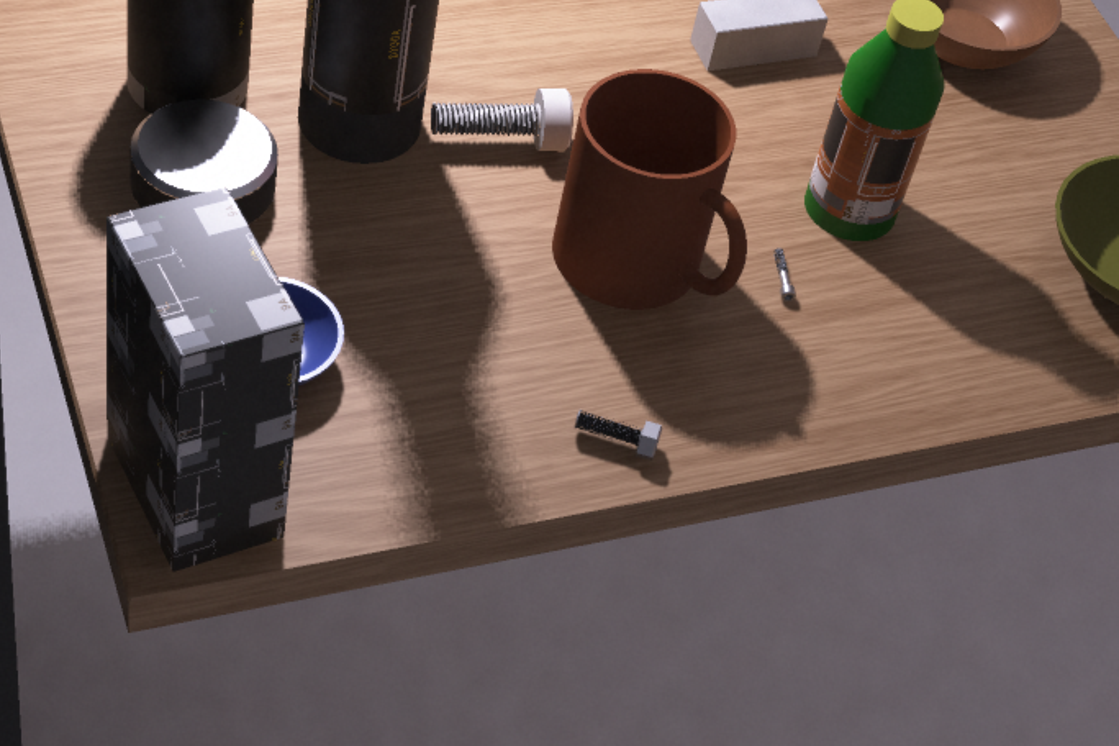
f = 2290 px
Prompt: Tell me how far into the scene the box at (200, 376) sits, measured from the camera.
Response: 41.7 in

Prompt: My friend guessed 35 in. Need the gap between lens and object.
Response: 41.7 in

